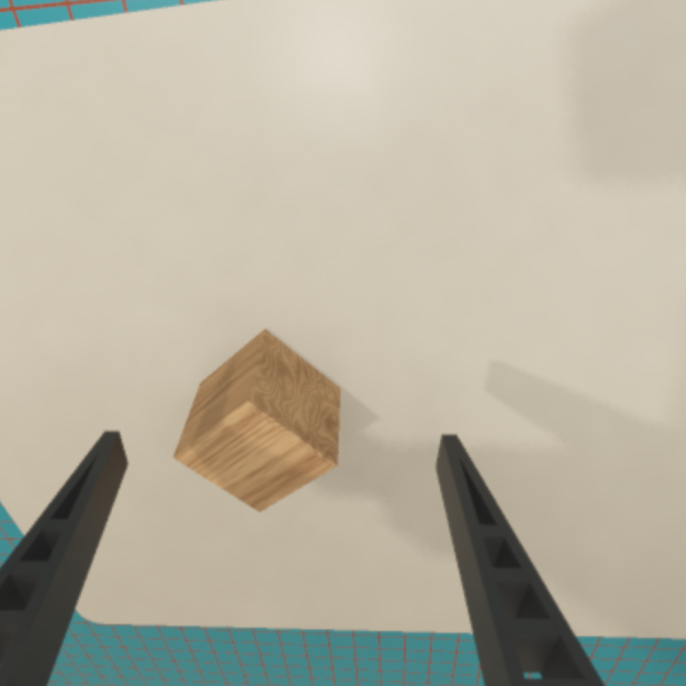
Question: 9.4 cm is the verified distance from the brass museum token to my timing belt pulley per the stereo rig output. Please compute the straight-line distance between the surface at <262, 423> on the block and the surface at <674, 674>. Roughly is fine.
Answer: It comes to 35 cm.

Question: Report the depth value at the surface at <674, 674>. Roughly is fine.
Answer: Close to 37 cm.

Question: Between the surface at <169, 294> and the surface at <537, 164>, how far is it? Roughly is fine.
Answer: That's roughly 14 cm.

